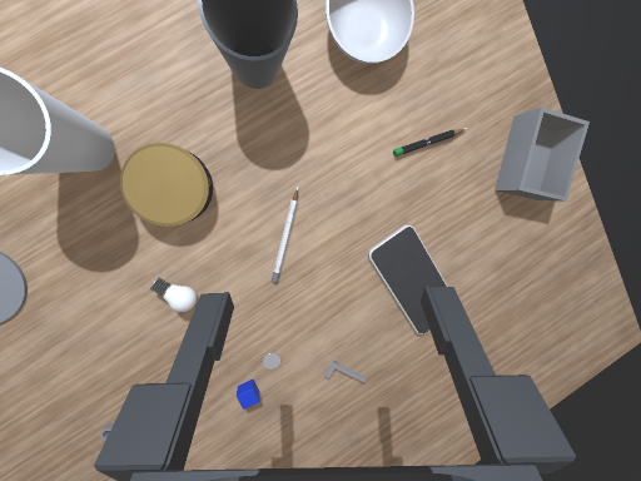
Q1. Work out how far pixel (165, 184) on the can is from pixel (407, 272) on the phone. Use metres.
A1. 0.307

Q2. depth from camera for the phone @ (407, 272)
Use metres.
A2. 0.388

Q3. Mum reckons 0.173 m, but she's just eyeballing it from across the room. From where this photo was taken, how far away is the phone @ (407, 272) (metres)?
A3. 0.388

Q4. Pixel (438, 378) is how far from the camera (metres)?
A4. 0.434

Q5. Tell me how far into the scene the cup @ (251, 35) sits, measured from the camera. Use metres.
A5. 0.313

